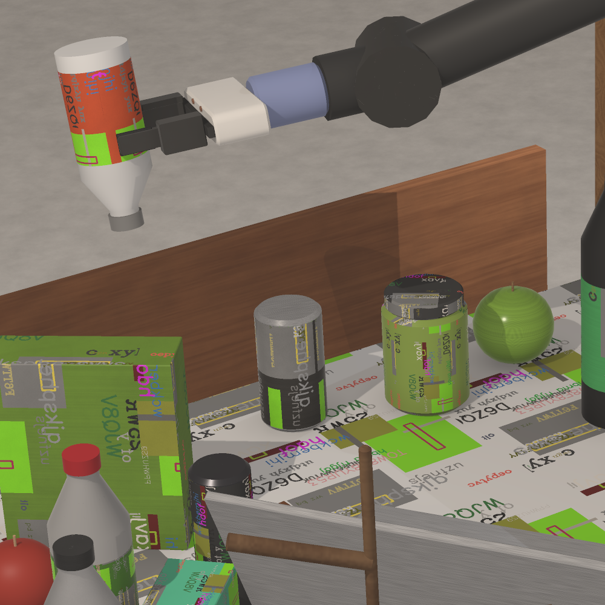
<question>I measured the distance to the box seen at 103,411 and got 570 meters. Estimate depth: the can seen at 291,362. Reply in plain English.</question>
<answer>Roughly 2.18 meters from the viewpoint.</answer>
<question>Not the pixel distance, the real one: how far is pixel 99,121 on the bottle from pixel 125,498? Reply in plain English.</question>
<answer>0.34 meters or so.</answer>
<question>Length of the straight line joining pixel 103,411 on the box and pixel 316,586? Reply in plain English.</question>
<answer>I get 0.3 meters.</answer>
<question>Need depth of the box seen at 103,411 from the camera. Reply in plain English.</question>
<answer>About 1.98 meters, going by the photo. Is 570 meters a typo?</answer>
